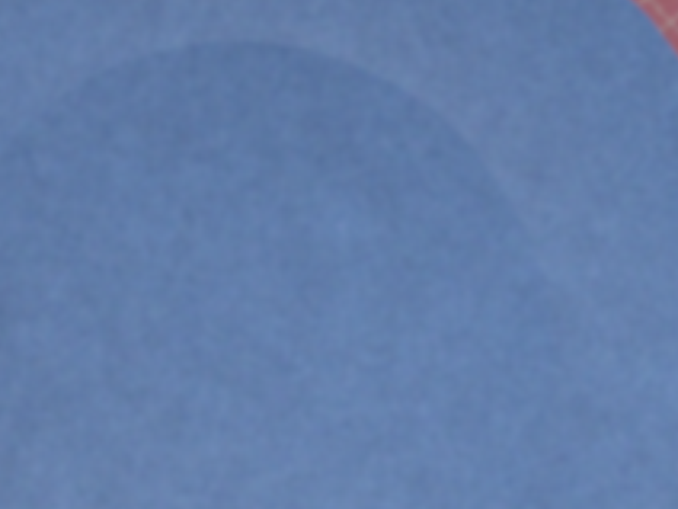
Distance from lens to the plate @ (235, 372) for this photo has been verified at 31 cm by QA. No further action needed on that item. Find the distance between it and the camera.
The camera is 31 cm from the plate @ (235, 372).
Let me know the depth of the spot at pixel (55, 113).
The camera is 31.7 cm from the spot at pixel (55, 113).
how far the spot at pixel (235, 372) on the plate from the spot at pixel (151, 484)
3.2 cm
